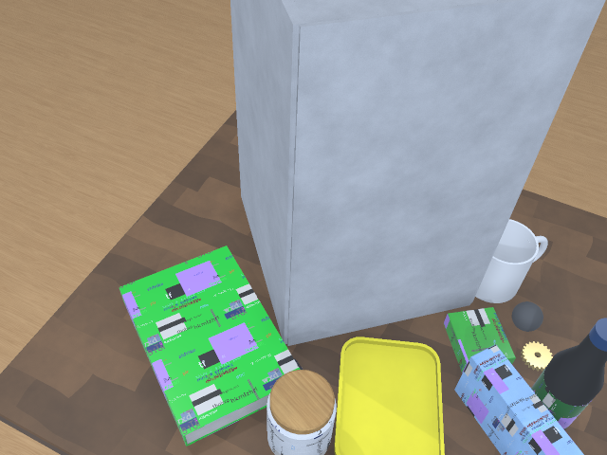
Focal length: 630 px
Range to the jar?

It's 0.705 meters away.

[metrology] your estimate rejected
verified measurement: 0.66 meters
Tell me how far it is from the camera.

It's 0.66 meters.

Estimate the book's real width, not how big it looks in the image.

0.158 meters

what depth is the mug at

Depth: 0.832 meters.

